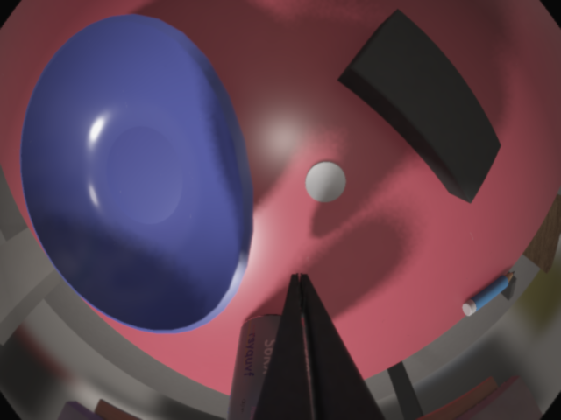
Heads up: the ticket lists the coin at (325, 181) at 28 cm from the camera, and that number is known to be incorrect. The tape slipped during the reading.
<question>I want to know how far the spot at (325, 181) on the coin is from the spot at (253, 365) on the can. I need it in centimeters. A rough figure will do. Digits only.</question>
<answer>11</answer>
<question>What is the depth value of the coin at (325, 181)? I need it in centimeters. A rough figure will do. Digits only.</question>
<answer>10</answer>
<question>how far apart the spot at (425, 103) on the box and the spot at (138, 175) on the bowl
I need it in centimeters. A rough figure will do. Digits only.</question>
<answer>15</answer>
